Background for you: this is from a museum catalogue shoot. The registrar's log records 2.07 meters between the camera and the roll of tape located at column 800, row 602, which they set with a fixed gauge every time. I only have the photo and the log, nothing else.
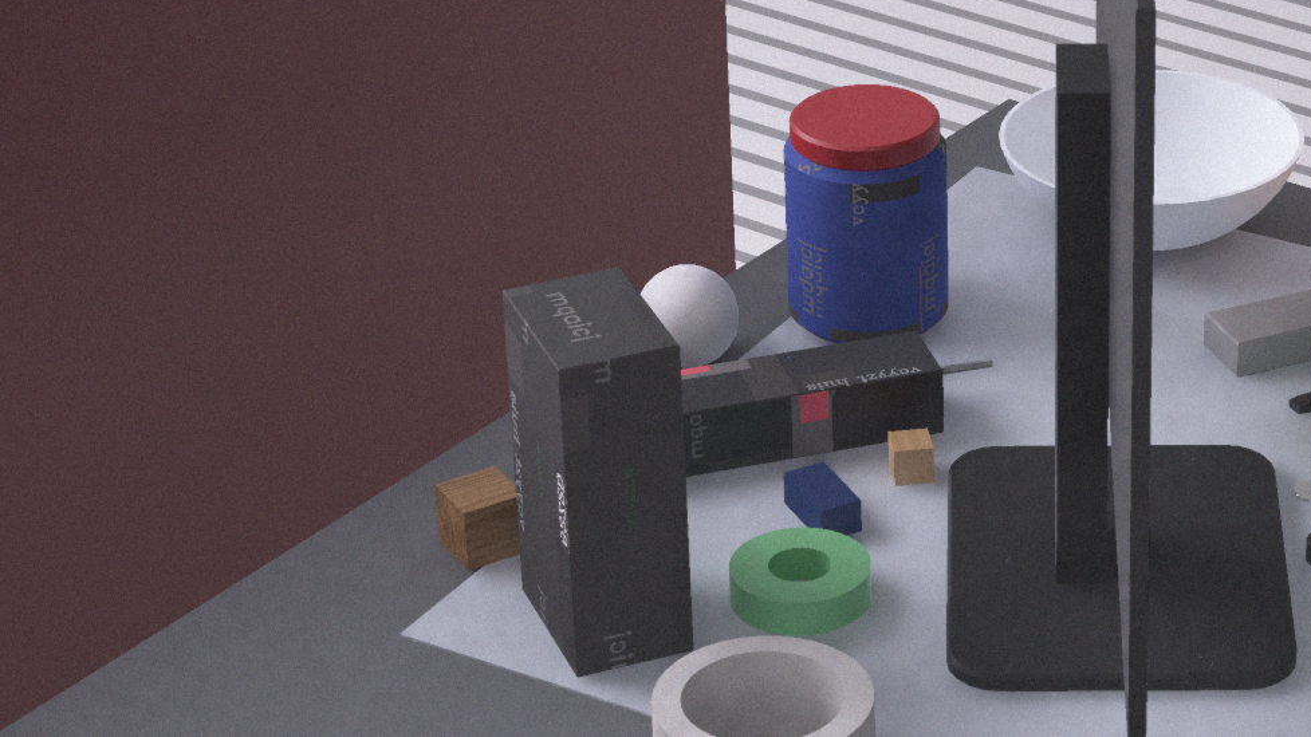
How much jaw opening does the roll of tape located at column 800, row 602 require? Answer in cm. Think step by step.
Distance from the camera = 207.0 cm (given)
Opposite edges: (729, 581), (870, 581)
Size in the image = 870 - 729 = 141 px
Focal length ≈ 4200 px
True size = distance from the camera * size in the image / focal length = 207.0 * 141 / 4200 = 6.9 cm
